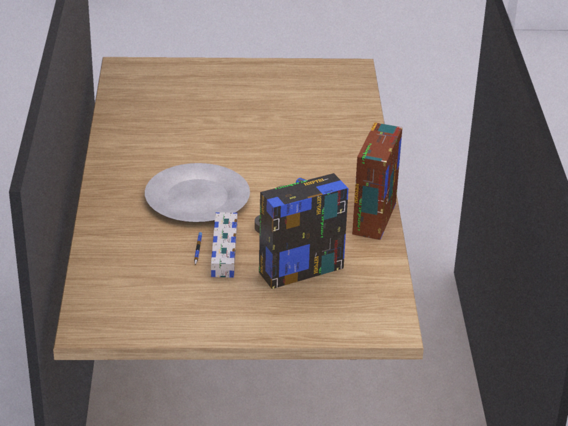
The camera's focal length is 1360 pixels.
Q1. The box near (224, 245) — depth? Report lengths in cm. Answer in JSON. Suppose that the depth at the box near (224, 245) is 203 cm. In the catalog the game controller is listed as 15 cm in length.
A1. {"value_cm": 203}

